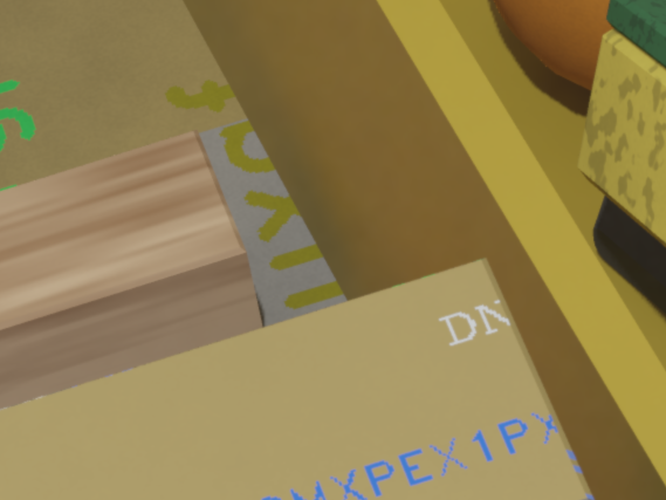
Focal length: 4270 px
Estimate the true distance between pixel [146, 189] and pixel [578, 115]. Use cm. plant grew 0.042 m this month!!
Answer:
8.3
